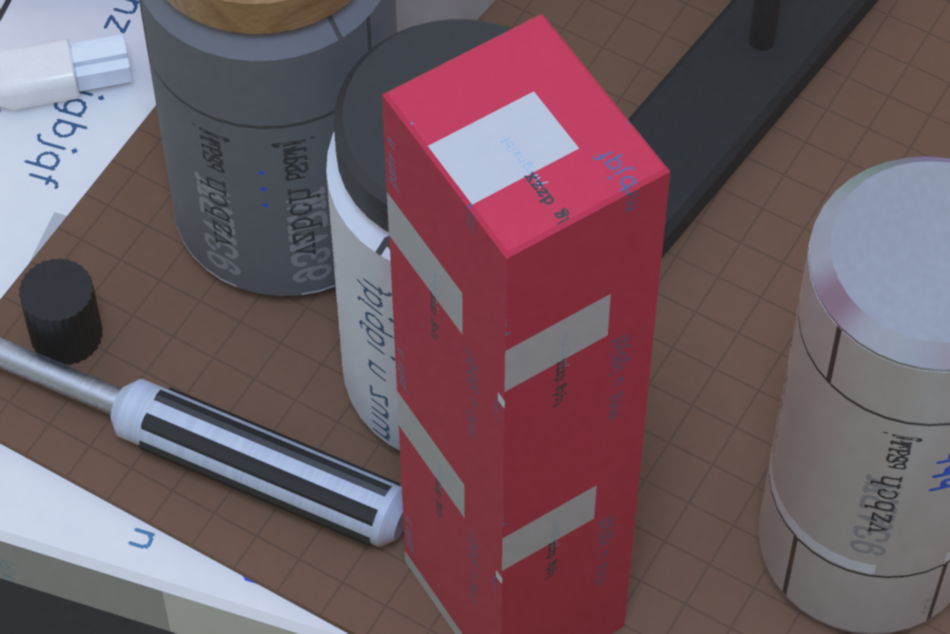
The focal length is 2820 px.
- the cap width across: 1.8cm.
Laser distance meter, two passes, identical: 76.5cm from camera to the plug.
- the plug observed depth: 76.5cm.
